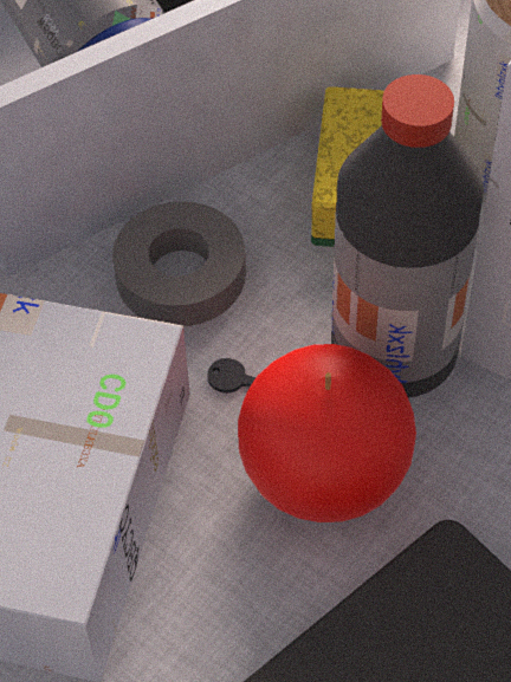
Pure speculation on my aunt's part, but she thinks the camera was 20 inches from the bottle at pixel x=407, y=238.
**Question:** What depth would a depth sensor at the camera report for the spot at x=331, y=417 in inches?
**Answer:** 25.1

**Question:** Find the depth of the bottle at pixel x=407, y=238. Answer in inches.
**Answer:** 24.8

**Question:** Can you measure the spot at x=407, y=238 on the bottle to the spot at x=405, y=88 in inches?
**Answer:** 2.6

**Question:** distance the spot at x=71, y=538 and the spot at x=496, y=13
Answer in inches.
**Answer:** 12.8

